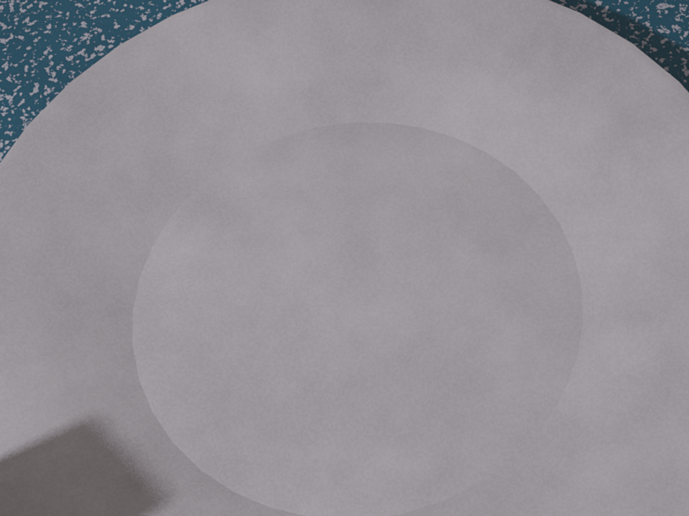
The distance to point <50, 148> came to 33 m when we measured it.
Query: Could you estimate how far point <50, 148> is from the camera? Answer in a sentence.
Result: It looks closer to 32.7 cm, so I'd double-check that 33 m.
